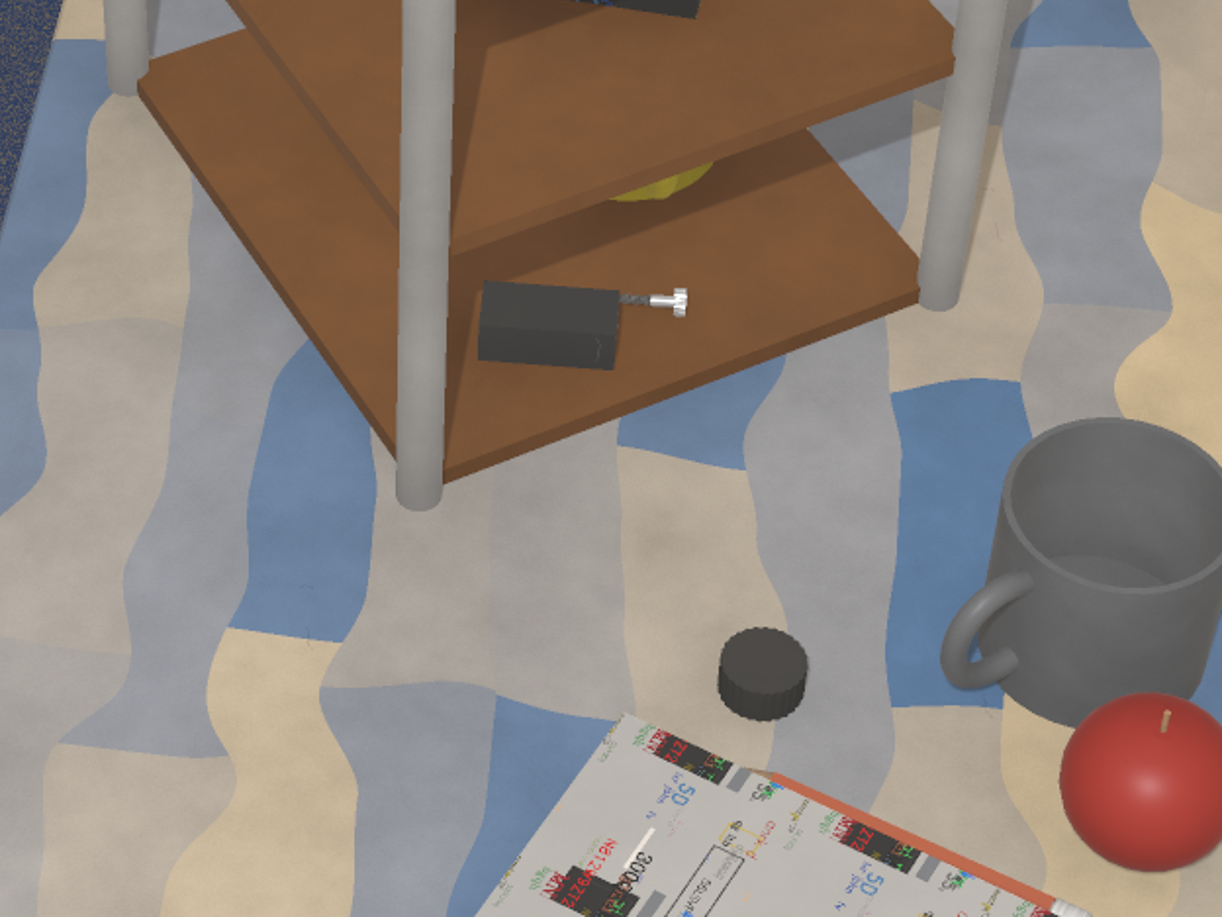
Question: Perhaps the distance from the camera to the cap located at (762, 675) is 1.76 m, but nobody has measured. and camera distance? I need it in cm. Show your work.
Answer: Actual size ~ 3.4 cm
Edges: (718, 669), (806, 679)
Size in pixels = sqrt((806 - 718)**2 + (679 - 669)**2) = 89 px
Focal length ~ 3920 px
Depth = focal length * actual size / size in pixels = 3920 * 3.4 / 89 = 149.8 cm
